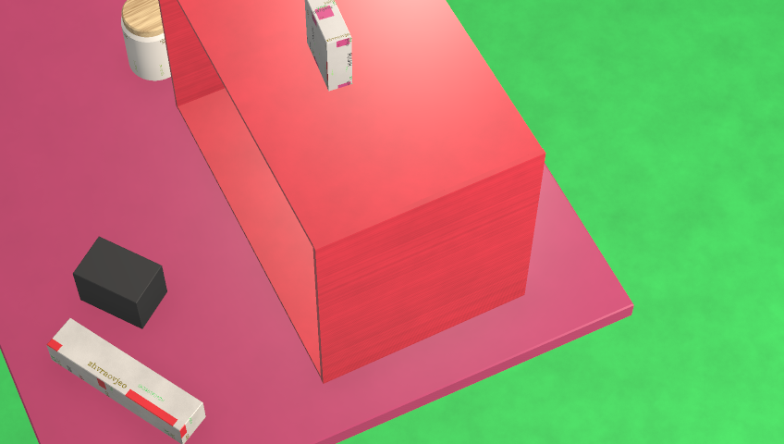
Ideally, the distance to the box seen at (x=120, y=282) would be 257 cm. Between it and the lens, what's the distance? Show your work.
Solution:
Actual size ~ 11.0 cm
Opposite edges: (79, 263), (160, 301)
Size in the image = sqrt((160 - 79)**2 + (301 - 263)**2) = 89 px
Focal length ~ 1740 px
Depth = focal length * actual size / size in the image = 1740 * 11.0 / 89 = 215.1 cm
